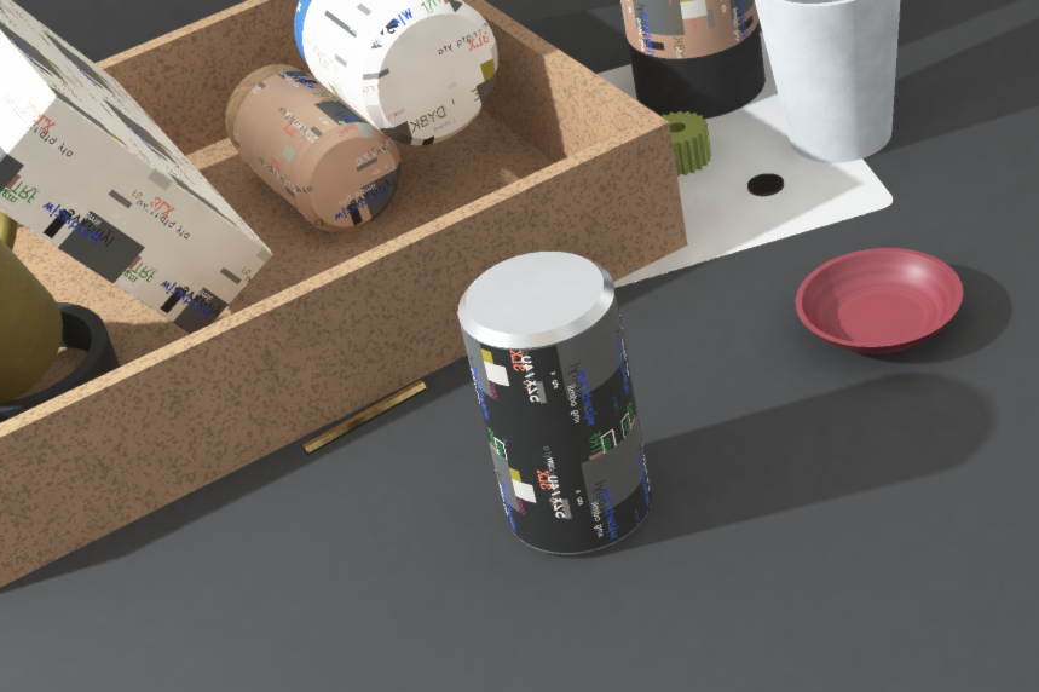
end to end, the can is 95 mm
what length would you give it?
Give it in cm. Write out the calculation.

Real size = 9.5 cm (given)
So the length is 9.5 cm.
